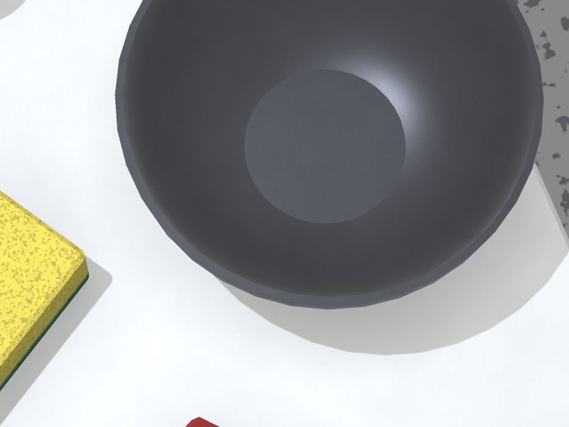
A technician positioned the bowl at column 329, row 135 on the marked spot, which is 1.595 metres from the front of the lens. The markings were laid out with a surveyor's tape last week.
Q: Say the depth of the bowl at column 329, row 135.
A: 1.595 metres
